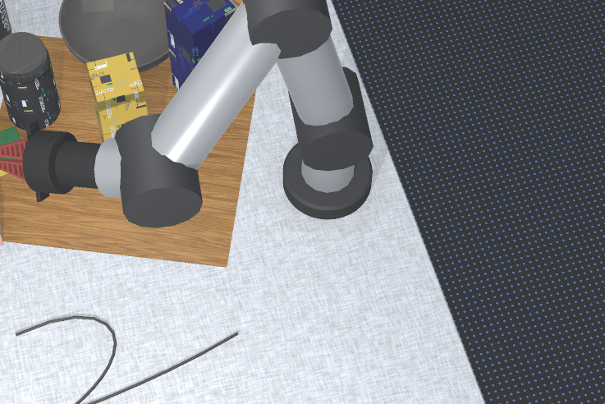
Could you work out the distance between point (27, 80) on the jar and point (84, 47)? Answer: Around 0.2 m
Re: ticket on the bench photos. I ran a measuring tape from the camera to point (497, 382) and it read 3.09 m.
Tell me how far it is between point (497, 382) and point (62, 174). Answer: Around 1.39 m
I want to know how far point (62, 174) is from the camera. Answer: Around 1.95 m
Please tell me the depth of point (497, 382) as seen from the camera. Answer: 3.09 m
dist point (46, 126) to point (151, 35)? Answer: Around 0.23 m
